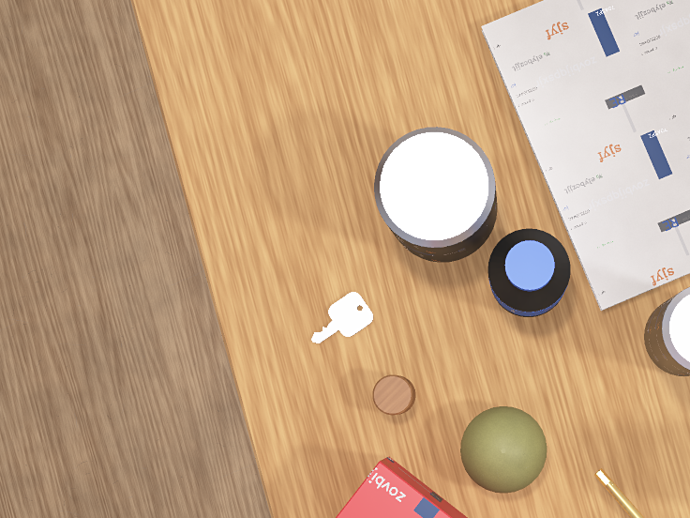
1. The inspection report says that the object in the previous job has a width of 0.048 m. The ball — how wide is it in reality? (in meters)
roughly 0.054 m
